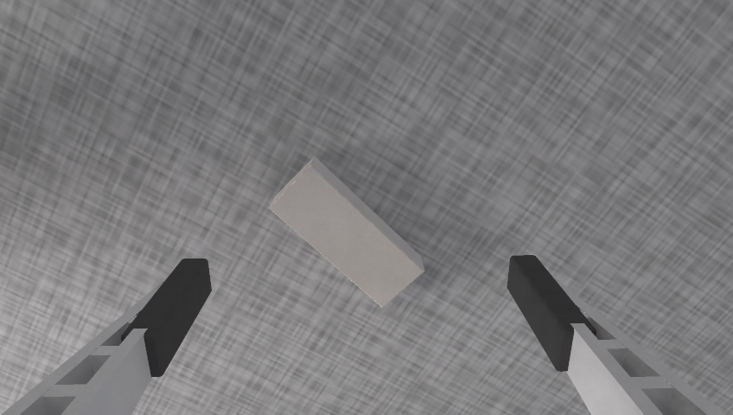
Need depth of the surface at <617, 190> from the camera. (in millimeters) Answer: Roughly 199 mm
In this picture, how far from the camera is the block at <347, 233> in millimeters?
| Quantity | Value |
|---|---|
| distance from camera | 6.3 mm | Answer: Roughly 188 mm. The 6.3 mm figure must have the wrong number or unit.
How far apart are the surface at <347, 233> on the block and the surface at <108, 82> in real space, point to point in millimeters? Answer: Roughly 109 mm
